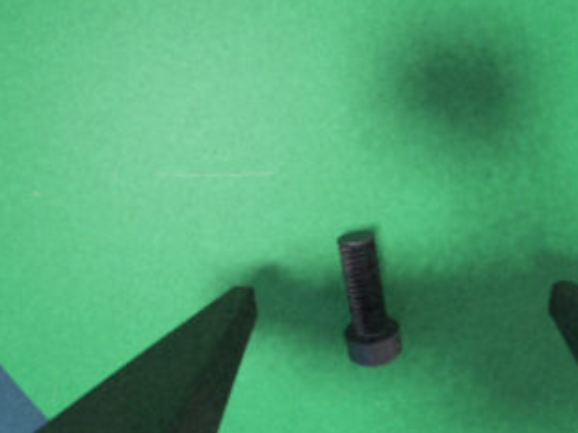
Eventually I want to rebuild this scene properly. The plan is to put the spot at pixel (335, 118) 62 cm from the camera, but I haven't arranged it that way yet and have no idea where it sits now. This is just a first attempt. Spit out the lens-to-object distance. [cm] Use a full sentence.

Measured from the camera, the spot at pixel (335, 118) is 12.8 cm away.

